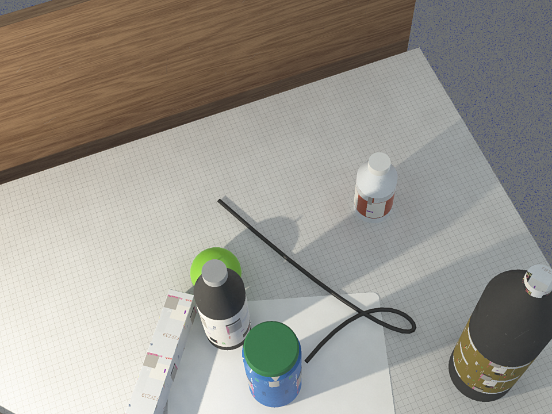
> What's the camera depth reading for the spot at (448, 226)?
1183 millimetres.
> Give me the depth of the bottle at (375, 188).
1109 millimetres.
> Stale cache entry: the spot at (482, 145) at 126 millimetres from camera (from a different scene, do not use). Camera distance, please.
2302 millimetres.
